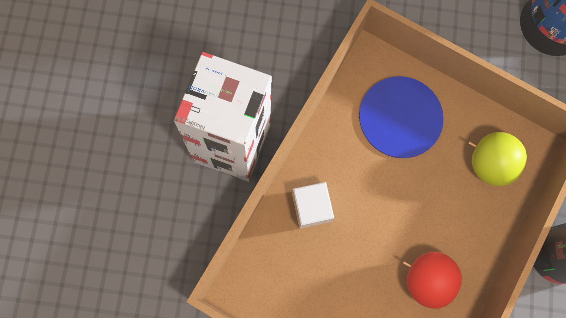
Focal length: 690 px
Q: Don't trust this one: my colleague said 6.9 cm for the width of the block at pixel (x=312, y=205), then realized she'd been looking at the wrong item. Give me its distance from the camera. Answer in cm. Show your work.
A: Physical span ≈ 4.0 cm
Edges: (295, 208), (330, 201)
Apparent span = √((330 - 295)² + (208 - 201)²) = 36 px
Depth = focal length · physical span / apparent span = 690 · 4.0 / 36 = 76.7 cm
